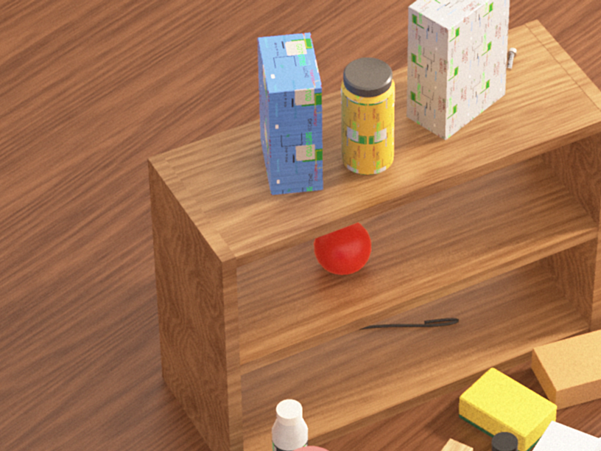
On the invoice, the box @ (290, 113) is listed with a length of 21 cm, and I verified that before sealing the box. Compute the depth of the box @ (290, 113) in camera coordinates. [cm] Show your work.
Real span = 21.0 cm (given)
Edges: (288, 34), (293, 193)
Span in the image = √((293 − 288)² + (193 − 34)²) = 159 px
Focal length ≈ 3020 px
Depth = focal length × real span ÷ span in the image = 3020 × 21.0 ÷ 159 = 398.9 cm
